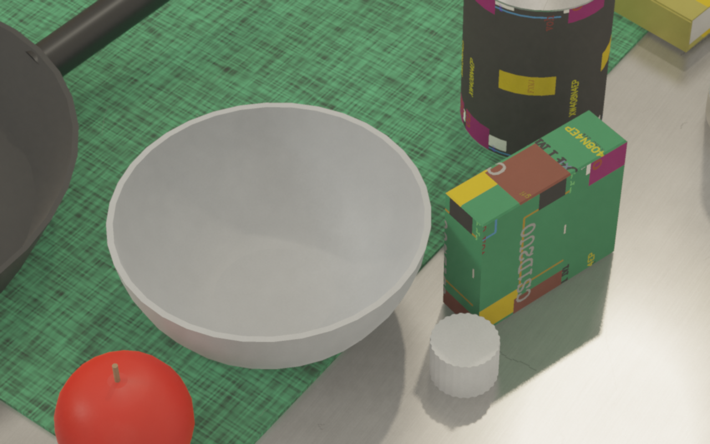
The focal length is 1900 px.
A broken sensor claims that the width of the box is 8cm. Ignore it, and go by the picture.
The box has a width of 9.9cm.
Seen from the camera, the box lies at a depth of 86.5cm.
